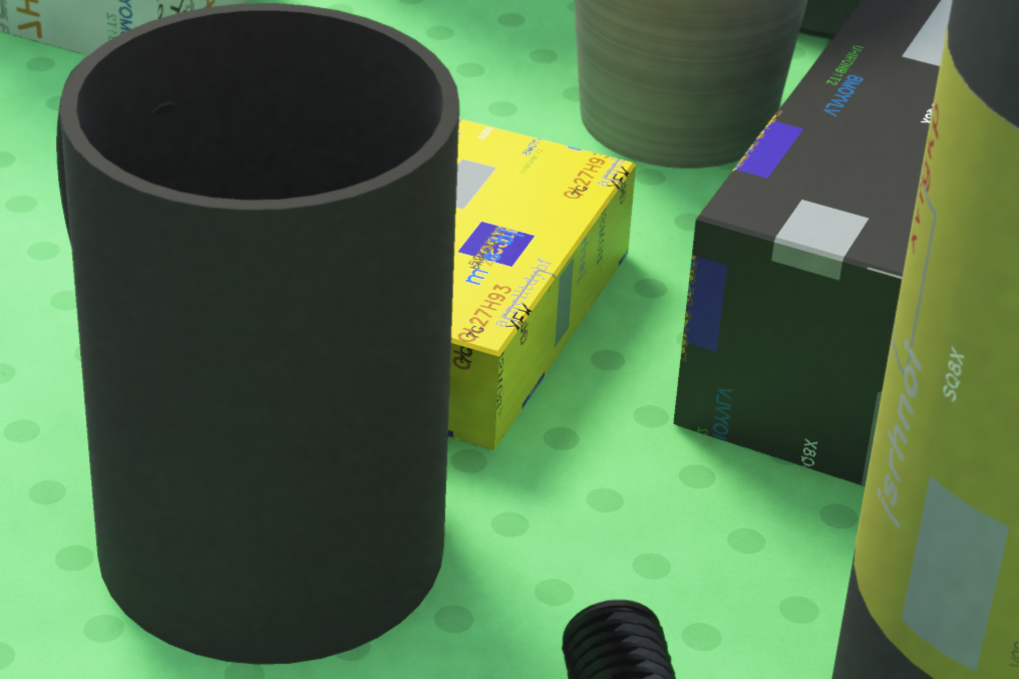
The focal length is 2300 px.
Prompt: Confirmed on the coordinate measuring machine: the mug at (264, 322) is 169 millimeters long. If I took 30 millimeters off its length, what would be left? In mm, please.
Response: 139 millimeters

